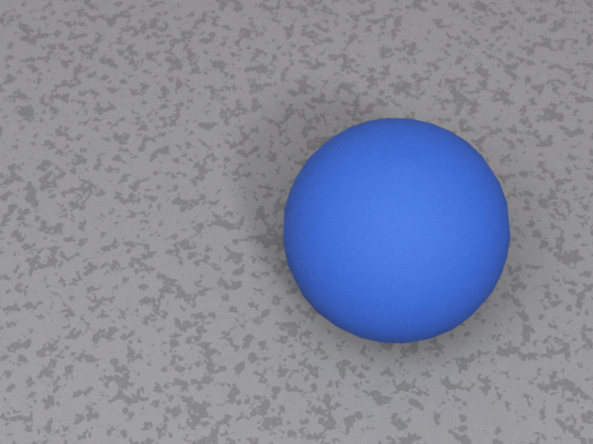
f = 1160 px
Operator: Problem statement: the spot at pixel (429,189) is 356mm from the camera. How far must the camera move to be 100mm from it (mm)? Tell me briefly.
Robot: Going by the figure you gave, it's 256mm.
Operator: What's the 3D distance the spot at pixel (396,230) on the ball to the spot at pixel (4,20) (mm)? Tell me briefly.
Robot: Straight line: 227mm.
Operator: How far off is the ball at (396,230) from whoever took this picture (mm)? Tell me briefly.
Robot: The depth is 353mm.
